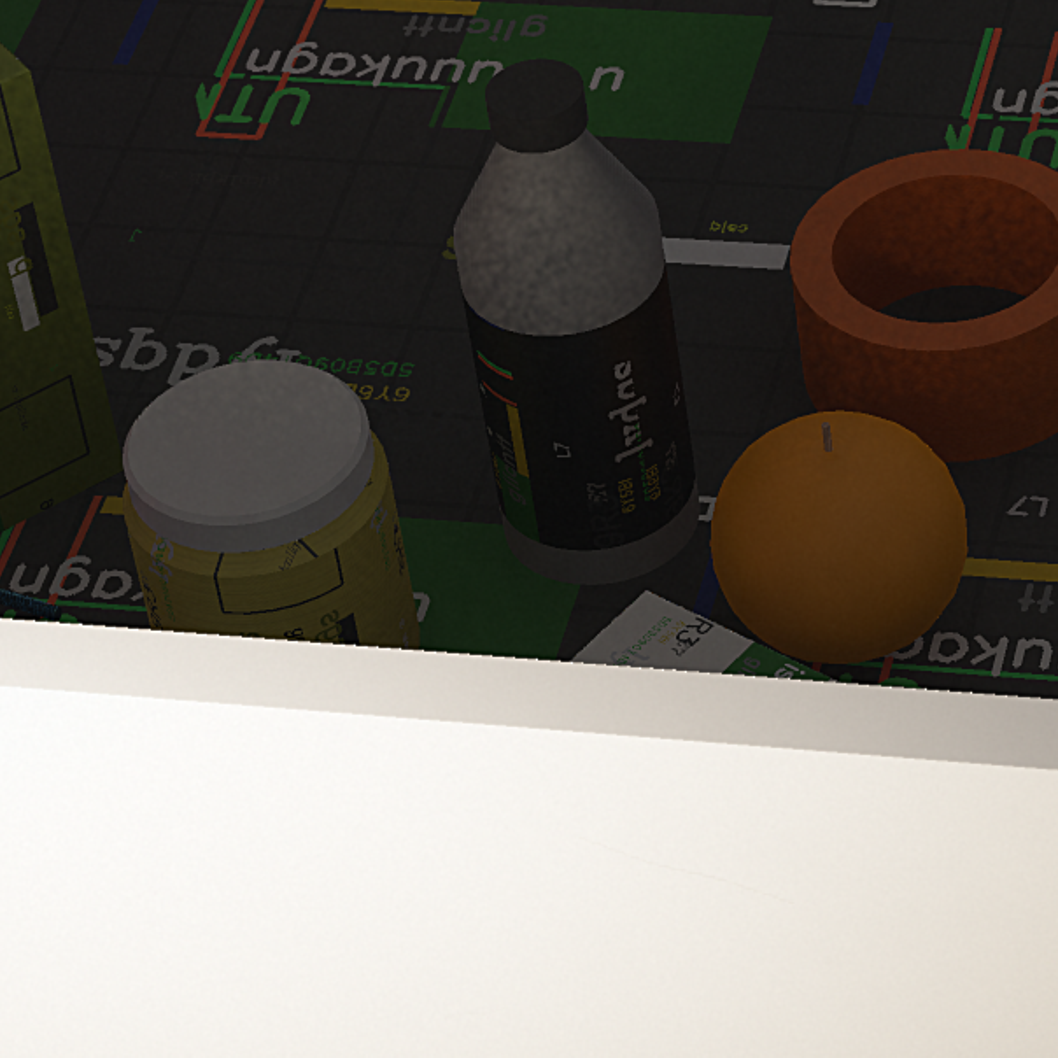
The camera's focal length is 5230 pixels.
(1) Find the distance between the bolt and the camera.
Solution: 5.5 ft from the camera.
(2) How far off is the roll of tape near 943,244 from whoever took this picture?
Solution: Approximately 5.8 ft.
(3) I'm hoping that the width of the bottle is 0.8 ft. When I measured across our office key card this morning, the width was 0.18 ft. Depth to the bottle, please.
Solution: Estimated at 5.3 ft.
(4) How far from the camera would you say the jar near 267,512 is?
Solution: 5.1 ft.
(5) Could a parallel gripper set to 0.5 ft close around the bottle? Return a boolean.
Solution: True
